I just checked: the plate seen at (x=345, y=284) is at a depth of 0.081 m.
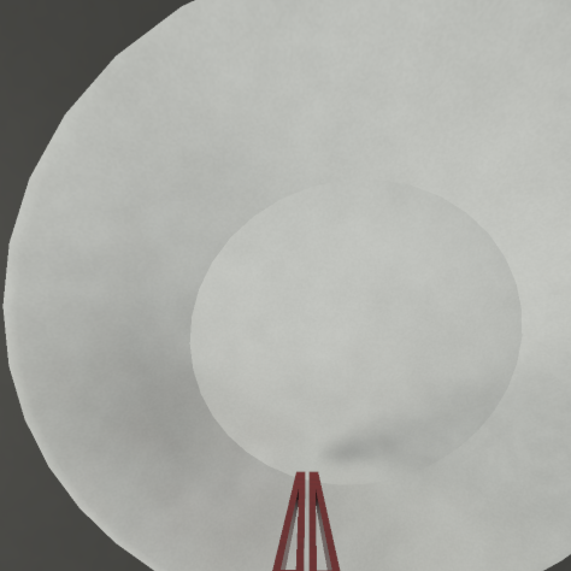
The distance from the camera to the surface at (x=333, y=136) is 0.07 m.
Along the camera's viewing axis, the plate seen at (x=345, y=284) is 0.081 m out.
